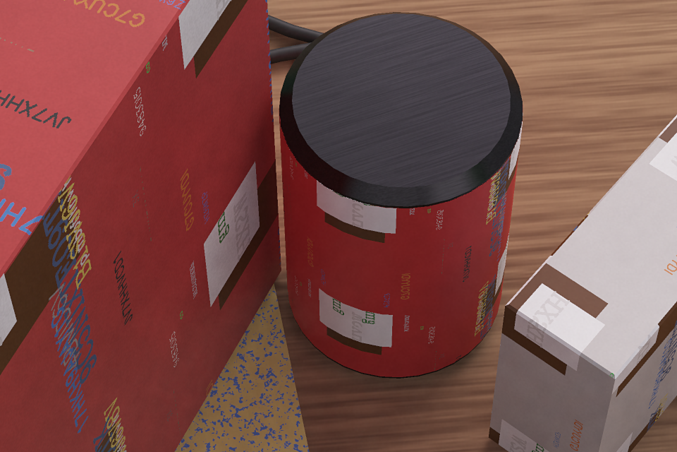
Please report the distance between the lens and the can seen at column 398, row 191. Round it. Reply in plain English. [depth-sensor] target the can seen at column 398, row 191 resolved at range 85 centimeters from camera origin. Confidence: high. It's 85 centimeters away.
